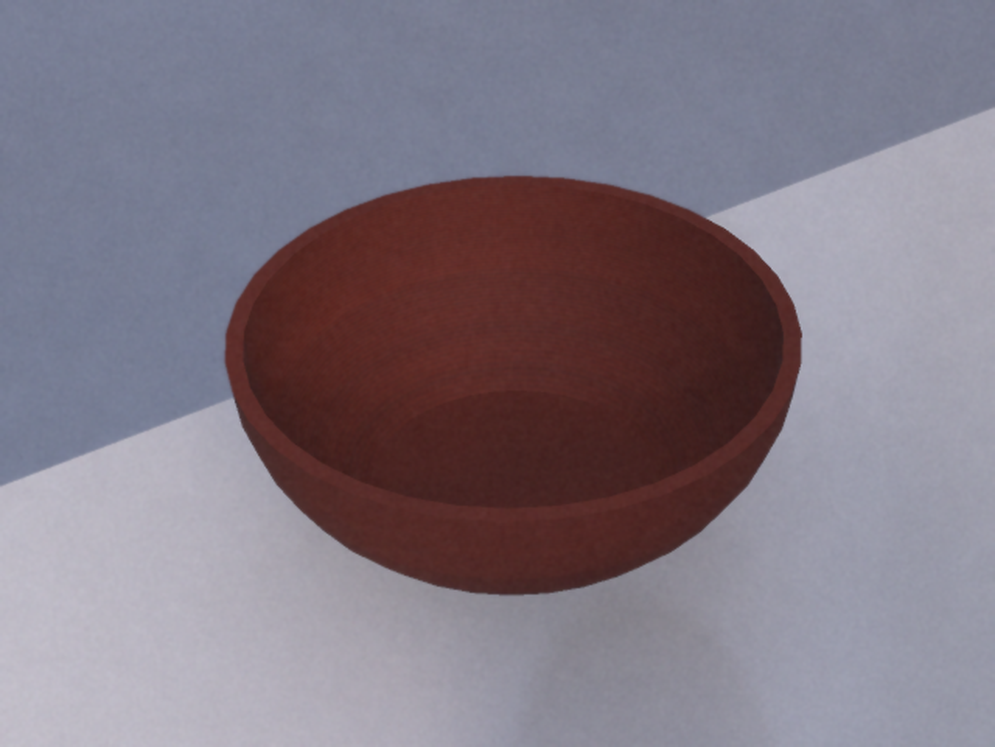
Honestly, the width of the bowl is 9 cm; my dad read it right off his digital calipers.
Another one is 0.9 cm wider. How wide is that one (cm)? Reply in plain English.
That comes to 9.9 cm.
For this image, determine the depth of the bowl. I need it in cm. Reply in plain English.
The camera is 43.8 cm from the bowl.
